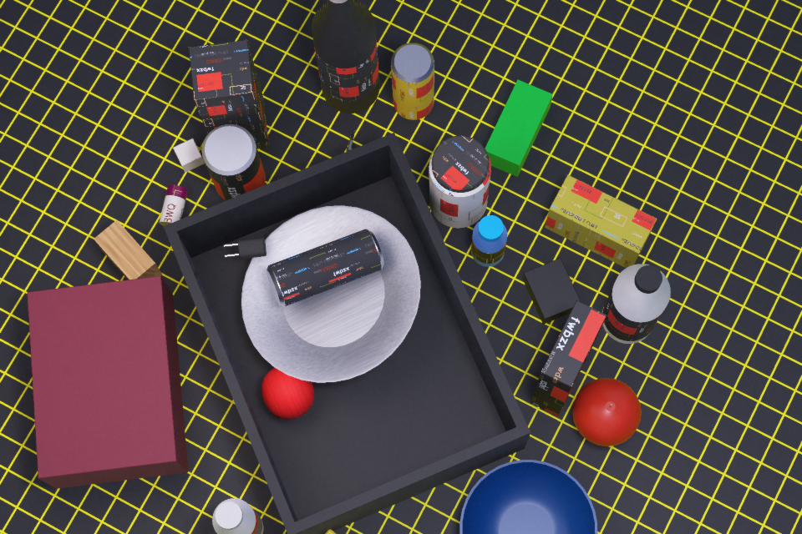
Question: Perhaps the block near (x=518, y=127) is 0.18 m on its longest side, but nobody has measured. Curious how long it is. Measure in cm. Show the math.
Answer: Distance from the camera ~ 197.6 cm
Opposite edges: (498, 168), (536, 88)
Size in the image = sqrt((536 - 498)**2 + (168 - 88)**2) = 89 px
Focal length ~ 1560 px
Real size = distance from the camera * size in the image / focal length = 197.6 * 89 / 1560 = 11.3 cm
